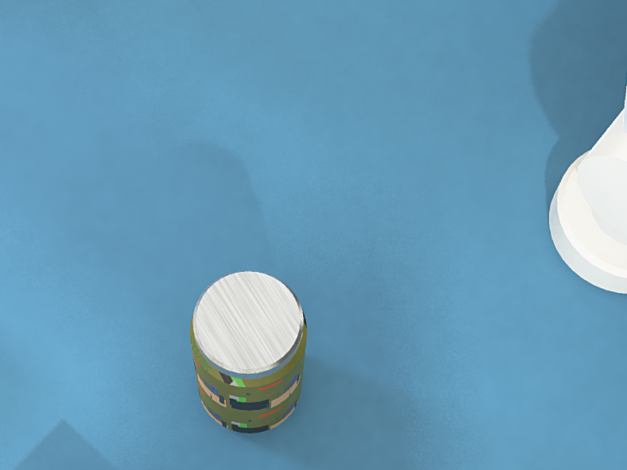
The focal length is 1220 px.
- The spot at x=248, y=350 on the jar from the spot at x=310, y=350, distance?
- 147 millimeters
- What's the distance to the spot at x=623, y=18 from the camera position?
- 979 millimeters
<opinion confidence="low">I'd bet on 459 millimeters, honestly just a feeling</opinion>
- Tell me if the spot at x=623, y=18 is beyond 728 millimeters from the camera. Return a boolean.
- true
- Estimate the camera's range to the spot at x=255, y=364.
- 710 millimeters
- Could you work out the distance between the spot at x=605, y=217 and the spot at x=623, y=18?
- 232 millimeters
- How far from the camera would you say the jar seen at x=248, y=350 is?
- 713 millimeters
